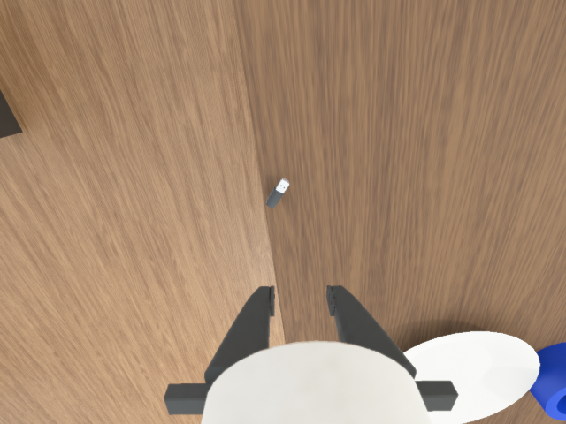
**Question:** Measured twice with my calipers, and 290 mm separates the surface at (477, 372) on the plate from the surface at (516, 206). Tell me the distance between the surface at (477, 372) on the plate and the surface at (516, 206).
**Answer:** It's 290 mm, as stated.

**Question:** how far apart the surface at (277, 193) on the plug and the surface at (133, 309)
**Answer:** 1712 mm

